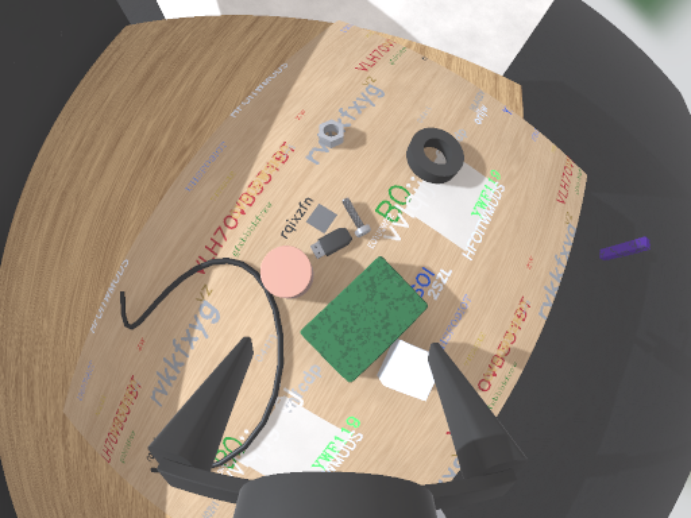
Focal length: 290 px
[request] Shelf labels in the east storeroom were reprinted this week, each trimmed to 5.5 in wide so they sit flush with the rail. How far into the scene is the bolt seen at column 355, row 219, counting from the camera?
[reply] Around 10.5 in.
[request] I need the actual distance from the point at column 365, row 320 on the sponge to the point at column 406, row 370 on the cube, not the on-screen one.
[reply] Around 2.1 in.
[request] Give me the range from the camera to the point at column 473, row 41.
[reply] Around 15.2 in.
